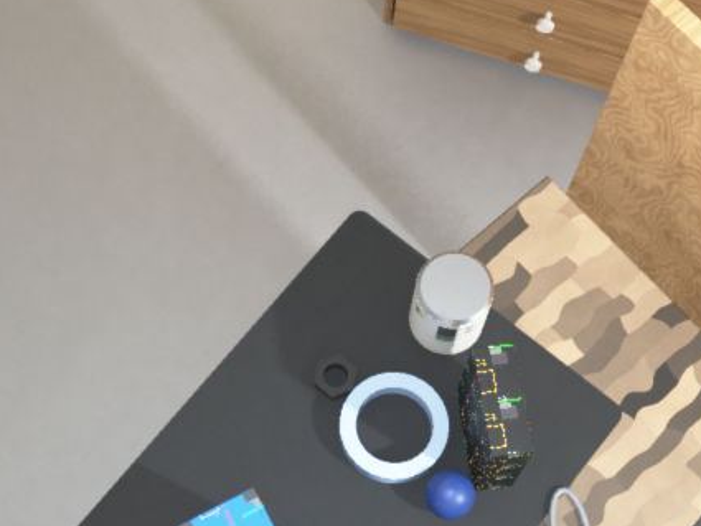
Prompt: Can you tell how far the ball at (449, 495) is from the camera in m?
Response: Looks like 1.44 m.

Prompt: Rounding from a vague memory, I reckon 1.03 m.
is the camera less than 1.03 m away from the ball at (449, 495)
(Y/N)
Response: N

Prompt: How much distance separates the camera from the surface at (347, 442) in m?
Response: 1.48 m.

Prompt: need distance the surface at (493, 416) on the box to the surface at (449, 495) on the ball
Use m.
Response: Approximately 0.13 m.

